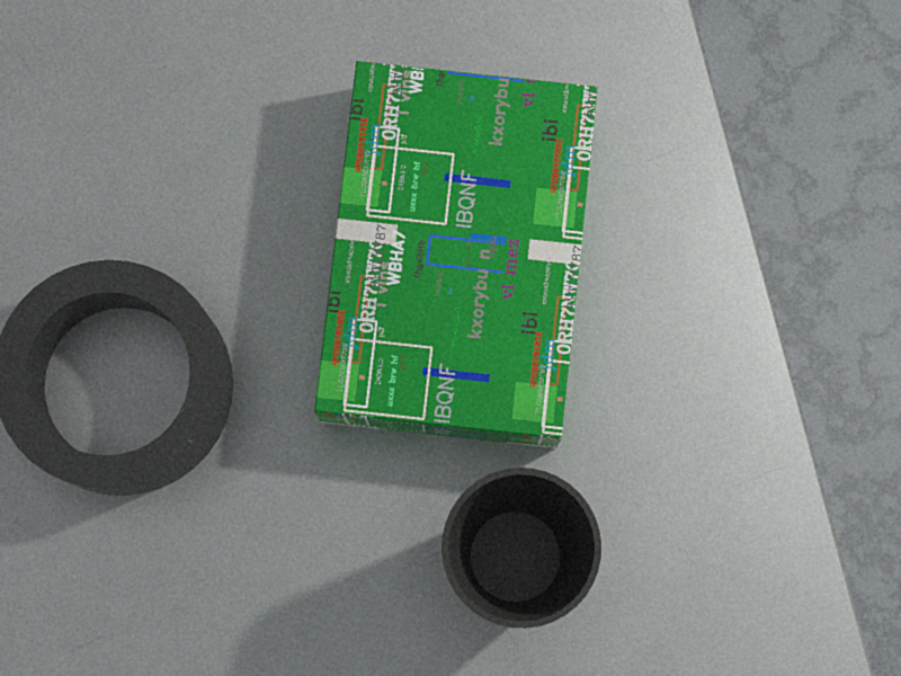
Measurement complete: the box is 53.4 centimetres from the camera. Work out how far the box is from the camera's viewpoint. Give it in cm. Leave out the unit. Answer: 53.4
